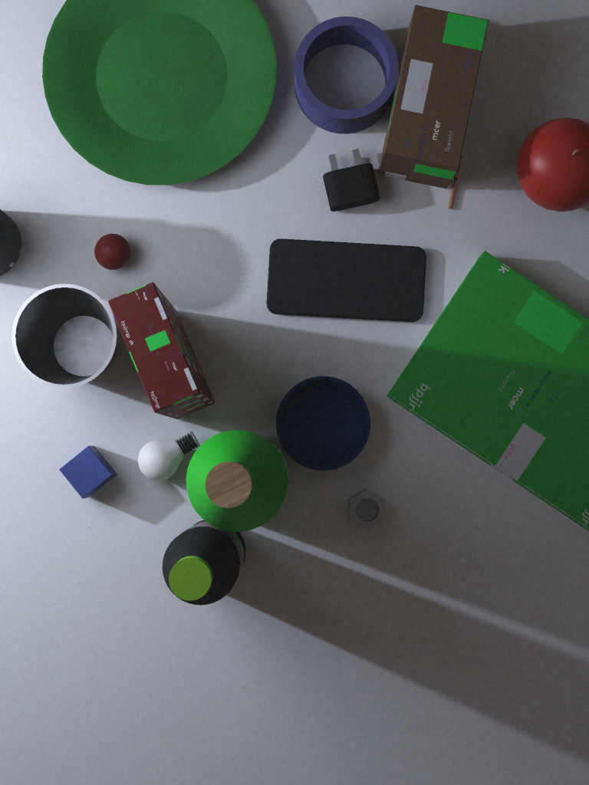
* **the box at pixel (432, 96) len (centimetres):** 14.8
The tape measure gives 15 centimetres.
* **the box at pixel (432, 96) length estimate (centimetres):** 15
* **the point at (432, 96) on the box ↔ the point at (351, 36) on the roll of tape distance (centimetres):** 11.7
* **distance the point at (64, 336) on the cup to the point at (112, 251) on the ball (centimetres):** 9.2
